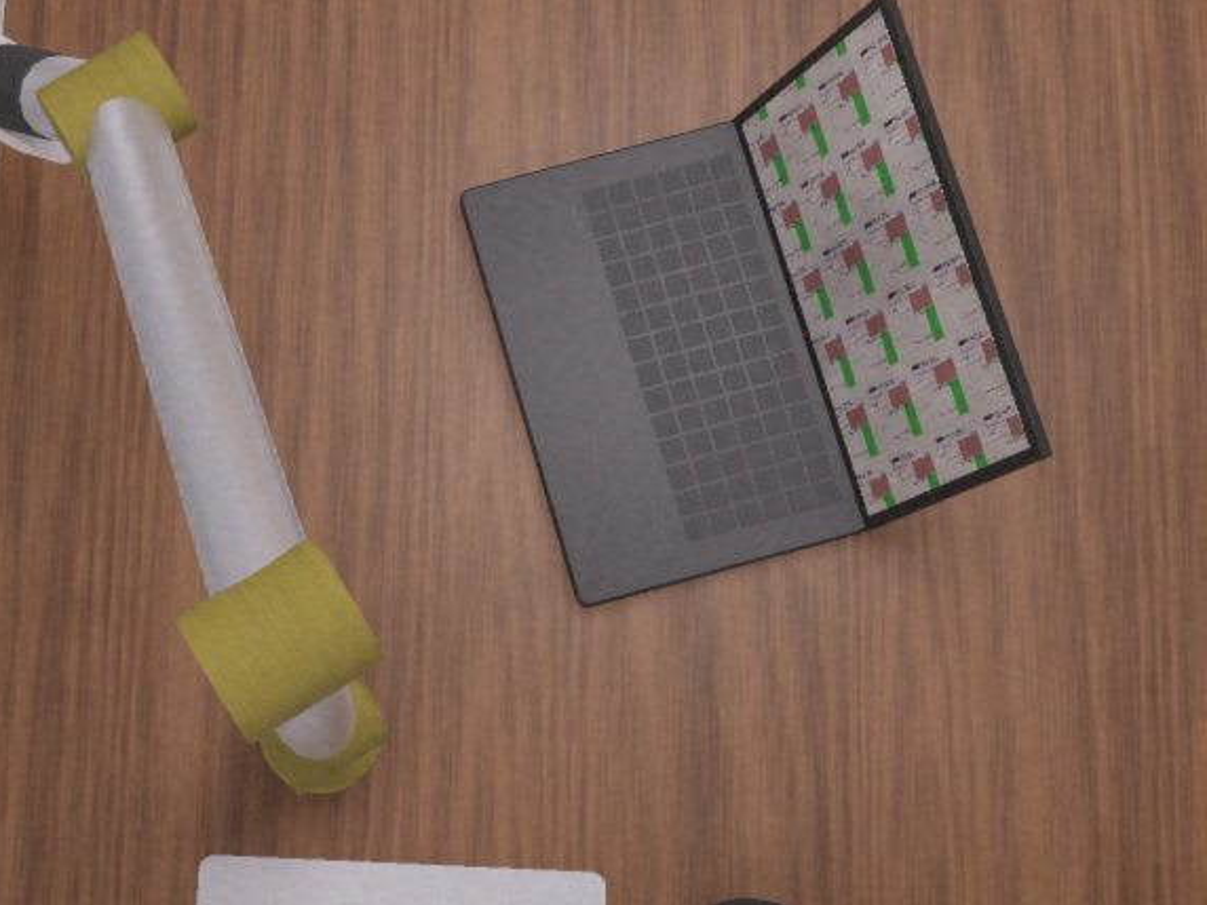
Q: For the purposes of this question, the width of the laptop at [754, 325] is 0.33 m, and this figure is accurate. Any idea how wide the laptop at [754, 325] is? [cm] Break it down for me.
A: Physical size = 33.0 cm, as given
There's nothing to calculate: the width is 33.0 cm.
